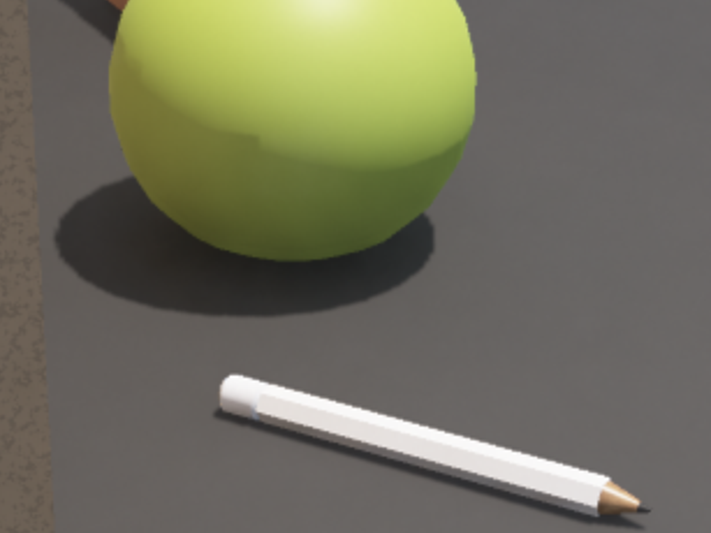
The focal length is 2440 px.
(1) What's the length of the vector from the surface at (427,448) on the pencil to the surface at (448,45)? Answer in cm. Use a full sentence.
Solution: The segment joining the surface at (427,448) on the pencil and the surface at (448,45) has a length of 9.9 cm.
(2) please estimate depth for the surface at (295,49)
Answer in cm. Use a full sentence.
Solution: In camera coordinates, the surface at (295,49) has a depth of 49.5 cm.
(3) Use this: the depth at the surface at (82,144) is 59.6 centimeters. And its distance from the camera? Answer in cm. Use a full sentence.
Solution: Measured from the camera, the surface at (82,144) is 59.6 cm away.
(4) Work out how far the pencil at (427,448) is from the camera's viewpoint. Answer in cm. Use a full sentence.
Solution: The pencil at (427,448) has a depth from the camera of 45.5 cm.
